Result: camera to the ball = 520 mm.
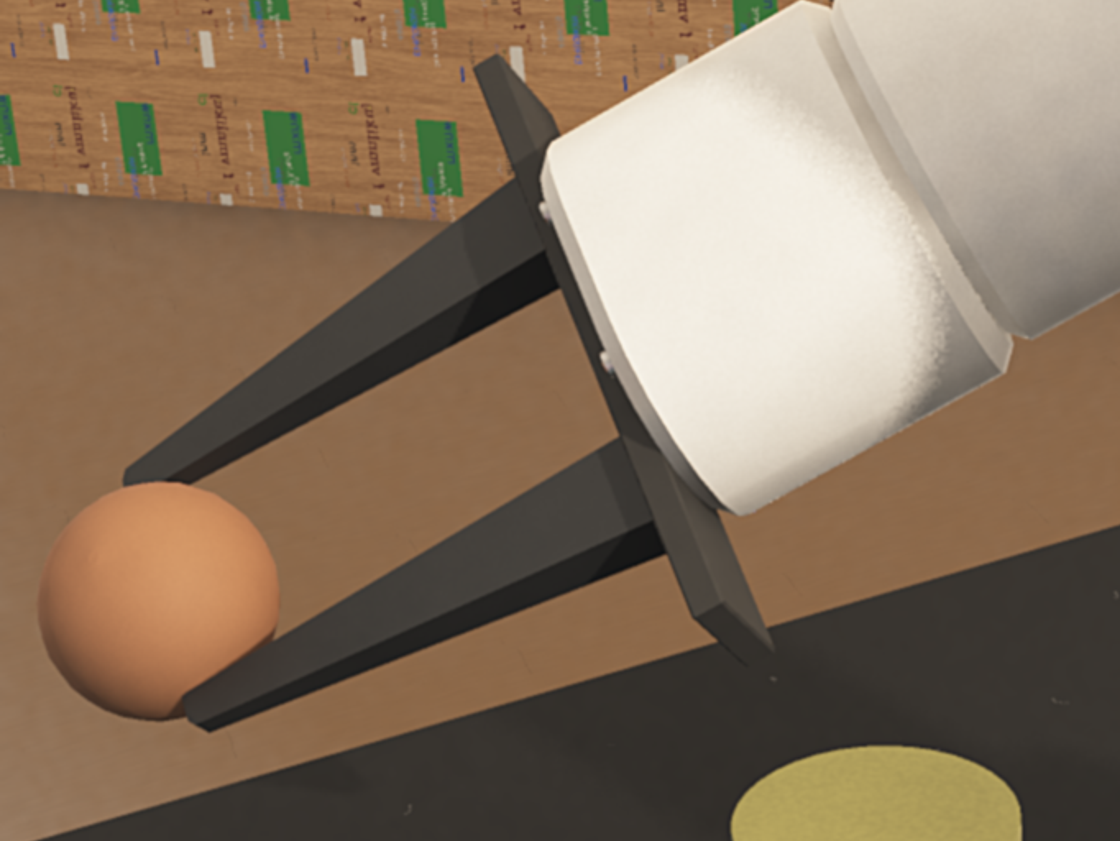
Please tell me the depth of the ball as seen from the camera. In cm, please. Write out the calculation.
Distance ≈ 52.0 cm, as given
There's nothing to calculate: the depth is 52.0 cm.
